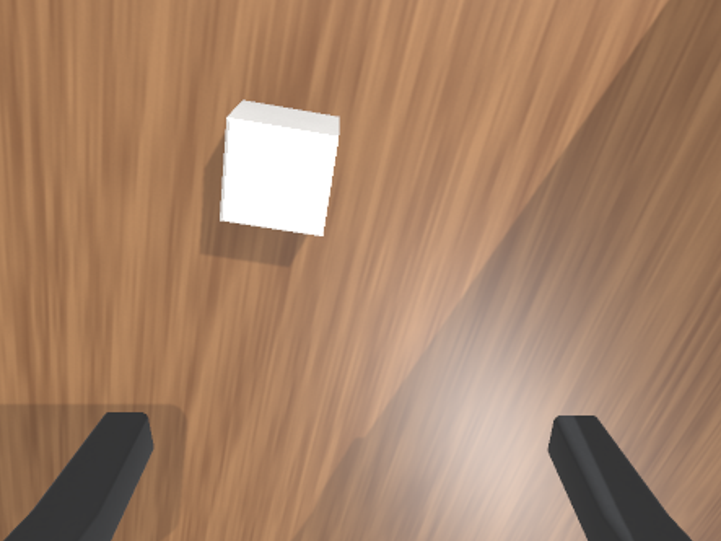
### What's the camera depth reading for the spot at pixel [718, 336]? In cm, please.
18.7

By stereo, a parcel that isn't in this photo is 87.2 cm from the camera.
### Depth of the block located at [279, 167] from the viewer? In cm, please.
13.2

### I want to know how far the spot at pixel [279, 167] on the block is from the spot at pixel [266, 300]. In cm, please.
5.8

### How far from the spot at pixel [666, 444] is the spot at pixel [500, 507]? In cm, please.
6.8

